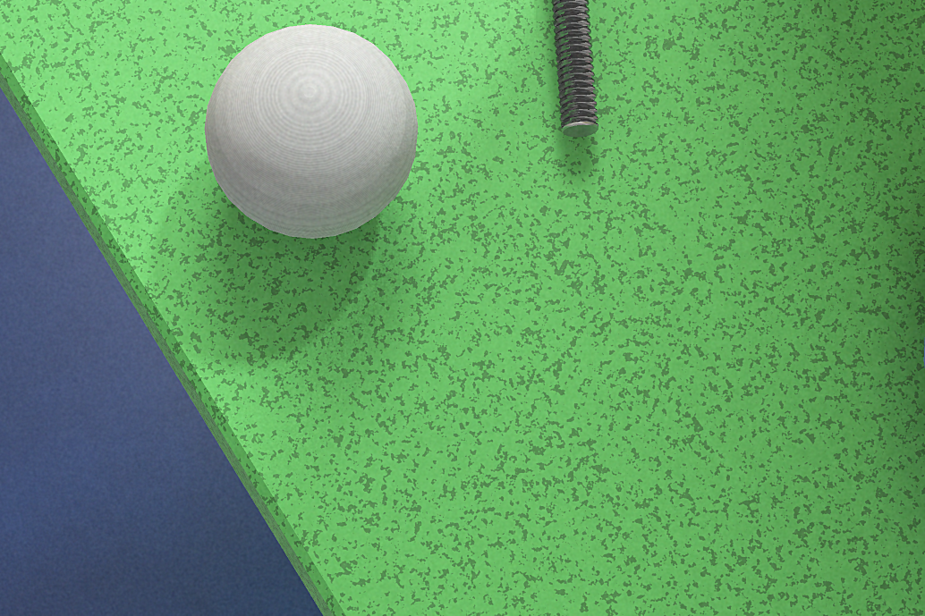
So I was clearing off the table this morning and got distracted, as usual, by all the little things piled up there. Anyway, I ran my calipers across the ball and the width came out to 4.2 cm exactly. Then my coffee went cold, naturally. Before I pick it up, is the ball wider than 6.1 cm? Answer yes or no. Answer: No
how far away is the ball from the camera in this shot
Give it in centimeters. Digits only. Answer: 44.5
